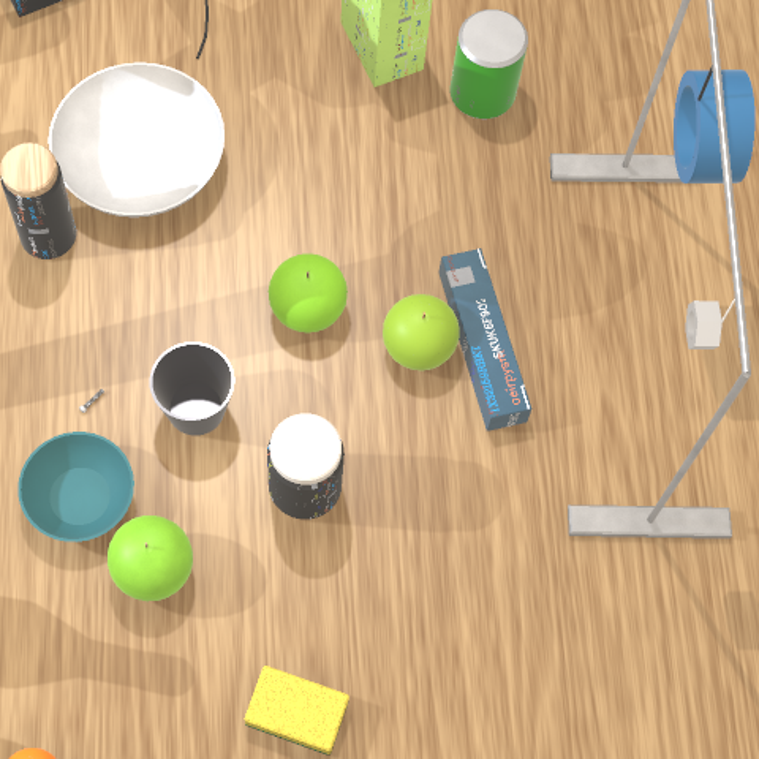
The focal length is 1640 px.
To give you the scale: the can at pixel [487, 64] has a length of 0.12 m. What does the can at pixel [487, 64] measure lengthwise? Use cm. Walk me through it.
Physical size ≈ 12.0 cm (from the question)
Answer: 12.0 cm
